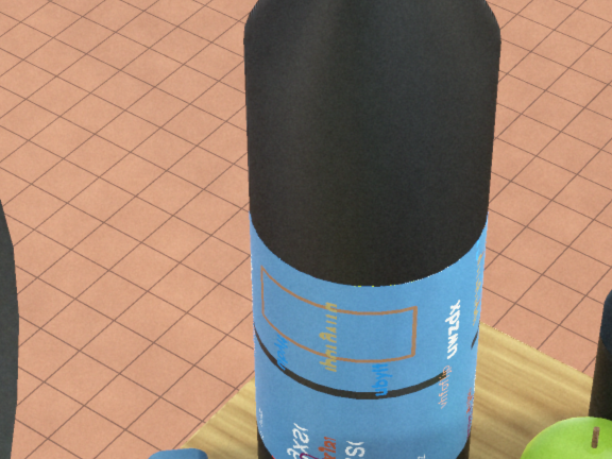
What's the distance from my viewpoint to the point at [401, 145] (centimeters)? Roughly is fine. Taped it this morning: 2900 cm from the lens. Roughly 64 cm. The 2900 cm figure must have the wrong number or unit.
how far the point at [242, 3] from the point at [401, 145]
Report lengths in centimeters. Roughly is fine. 202 cm
